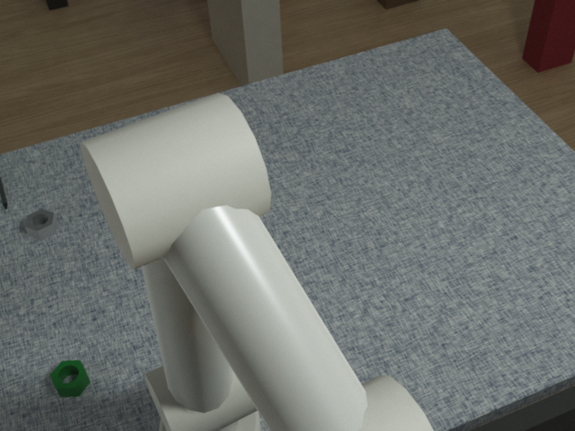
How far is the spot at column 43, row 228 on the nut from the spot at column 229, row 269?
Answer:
695 millimeters
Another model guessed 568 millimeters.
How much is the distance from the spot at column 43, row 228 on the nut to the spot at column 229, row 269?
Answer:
695 millimeters
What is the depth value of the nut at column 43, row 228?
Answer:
1074 millimeters
